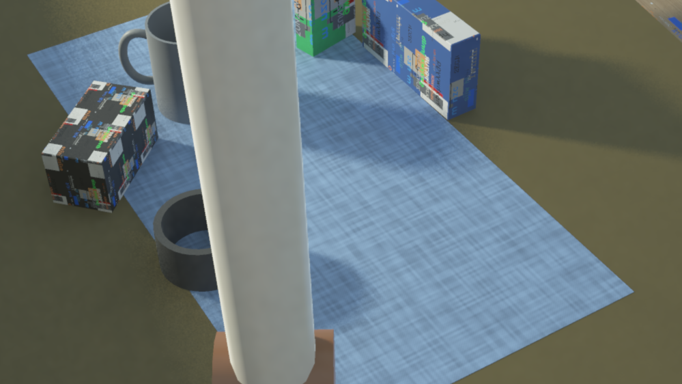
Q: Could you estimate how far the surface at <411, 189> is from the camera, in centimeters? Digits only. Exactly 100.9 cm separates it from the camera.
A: 100.9
